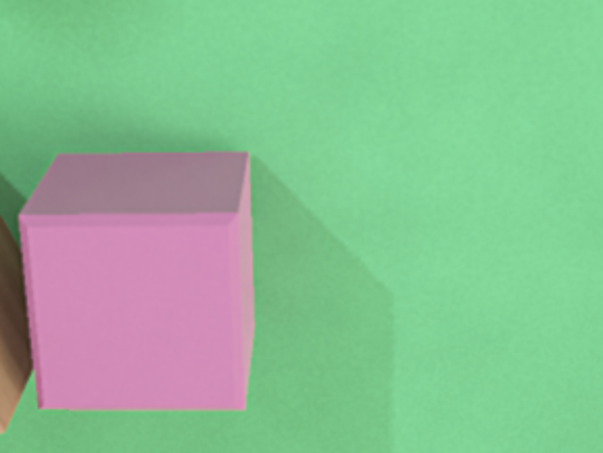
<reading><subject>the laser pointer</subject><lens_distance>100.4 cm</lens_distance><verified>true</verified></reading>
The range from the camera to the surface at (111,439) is 22.6 cm.
